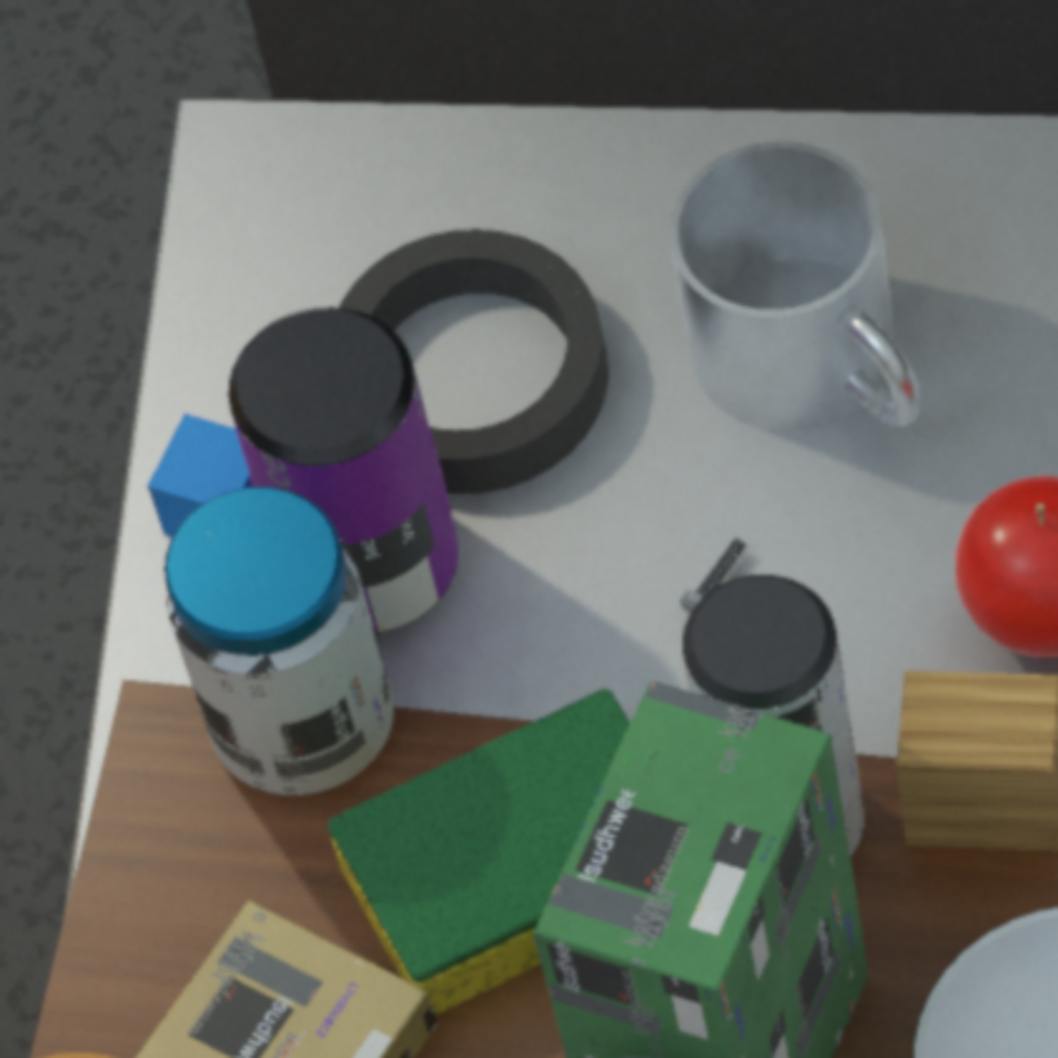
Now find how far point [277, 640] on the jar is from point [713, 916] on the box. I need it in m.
0.23 metres
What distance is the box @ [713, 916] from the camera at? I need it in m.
1.86 metres
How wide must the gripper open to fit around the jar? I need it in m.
0.07 metres
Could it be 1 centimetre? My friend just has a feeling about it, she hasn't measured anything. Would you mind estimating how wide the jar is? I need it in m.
0.07 metres
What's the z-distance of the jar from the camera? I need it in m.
1.99 metres
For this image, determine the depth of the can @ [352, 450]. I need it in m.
2.01 metres
